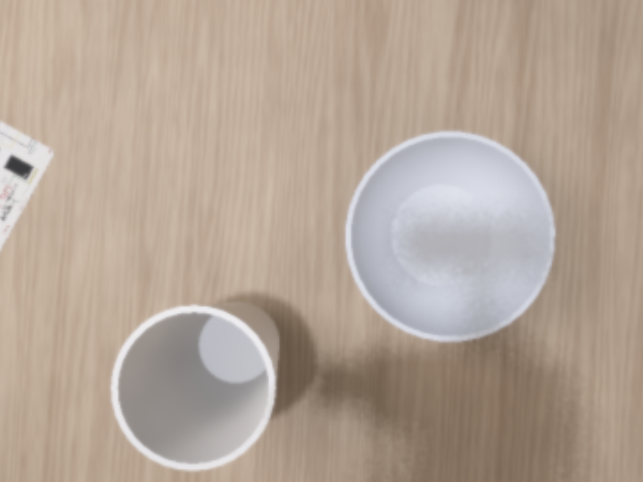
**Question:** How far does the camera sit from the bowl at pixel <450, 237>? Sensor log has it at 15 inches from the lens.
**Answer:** 15 inches.

